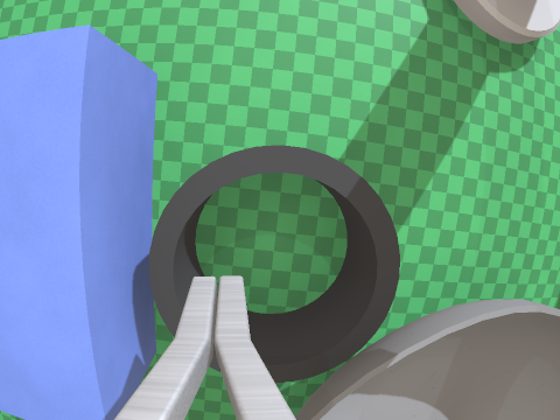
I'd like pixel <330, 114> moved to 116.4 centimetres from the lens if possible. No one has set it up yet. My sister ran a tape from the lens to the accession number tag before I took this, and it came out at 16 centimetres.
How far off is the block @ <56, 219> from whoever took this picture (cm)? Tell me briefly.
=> It's roughly 9.2 centimetres from the lens.
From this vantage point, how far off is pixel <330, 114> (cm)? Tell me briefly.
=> 16.6 centimetres or so.
